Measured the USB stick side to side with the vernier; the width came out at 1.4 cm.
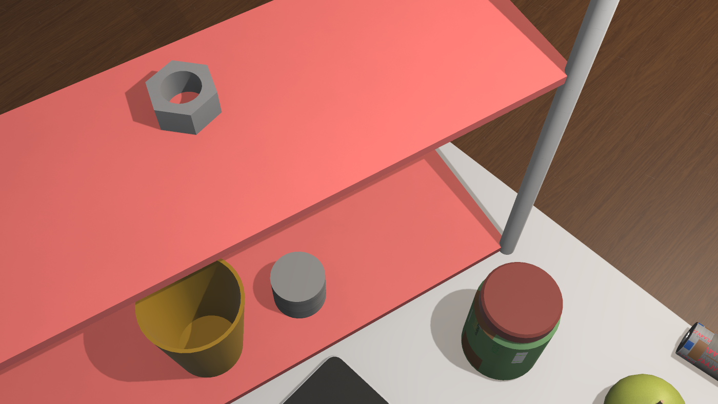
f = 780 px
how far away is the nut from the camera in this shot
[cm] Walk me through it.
Physical size ≈ 3.8 cm
Opposite edges: (153, 107), (215, 87)
Size in the image = √((215 - 153)² + (107 - 87)²) = 65 px
Depth = focal length × physical size / size in the image = 780 × 3.8 / 65 = 45.6 cm
